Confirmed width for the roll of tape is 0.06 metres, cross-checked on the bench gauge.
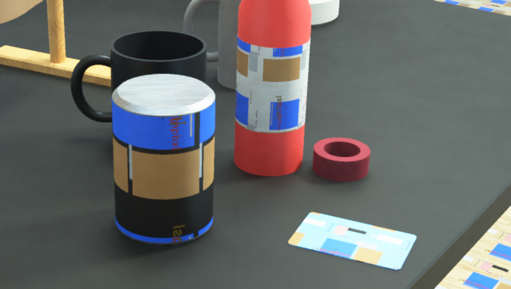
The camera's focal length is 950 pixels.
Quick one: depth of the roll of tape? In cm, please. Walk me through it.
True size ~ 6.0 cm (as stated)
Endpoints: (313, 157), (369, 162)
Size in the image = sqrt((369 - 313)**2 + (162 - 157)**2) = 56 px
Depth = focal length * true size / size in the image = 950 * 6.0 / 56 = 101.8 cm
